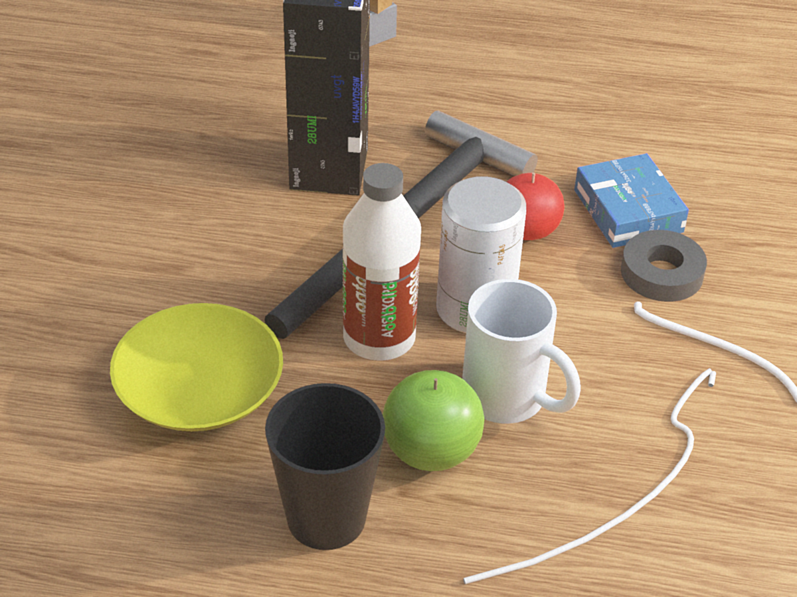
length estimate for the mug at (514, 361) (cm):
11.1
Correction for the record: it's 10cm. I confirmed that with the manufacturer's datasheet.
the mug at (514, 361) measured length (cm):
10
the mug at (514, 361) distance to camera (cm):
97.4
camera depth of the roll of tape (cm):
110.5
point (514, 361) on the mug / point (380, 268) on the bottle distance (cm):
11.2
